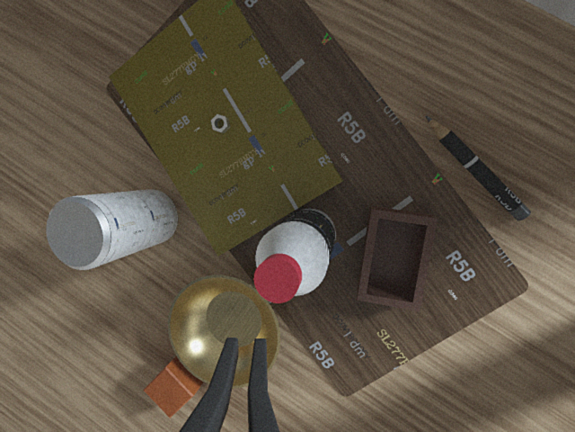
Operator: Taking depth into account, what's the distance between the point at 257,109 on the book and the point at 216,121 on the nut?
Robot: 4.5 cm
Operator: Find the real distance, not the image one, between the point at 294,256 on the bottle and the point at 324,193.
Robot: 14.8 cm
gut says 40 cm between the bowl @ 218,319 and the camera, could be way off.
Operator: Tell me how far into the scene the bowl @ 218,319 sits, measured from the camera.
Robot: 40.8 cm
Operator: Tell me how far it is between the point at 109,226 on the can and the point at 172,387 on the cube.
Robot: 21.1 cm
